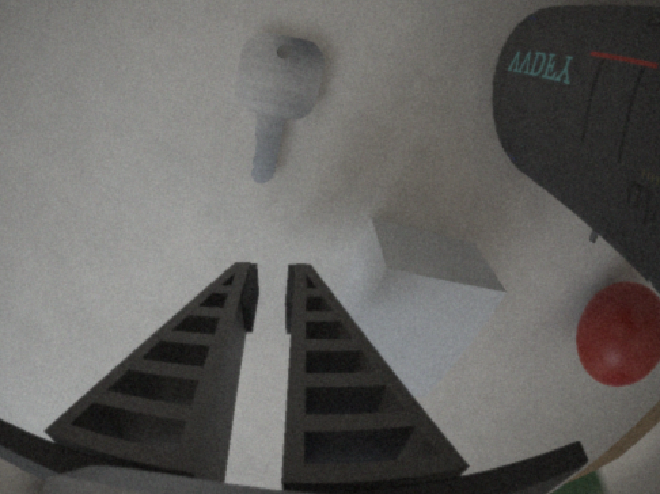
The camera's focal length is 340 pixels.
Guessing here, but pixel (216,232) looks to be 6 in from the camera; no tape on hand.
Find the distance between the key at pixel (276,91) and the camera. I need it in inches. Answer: 4 in.
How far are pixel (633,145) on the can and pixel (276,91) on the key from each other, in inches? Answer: 4 in.
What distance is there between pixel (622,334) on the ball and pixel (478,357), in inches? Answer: 3 in.
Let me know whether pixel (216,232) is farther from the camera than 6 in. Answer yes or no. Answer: No.
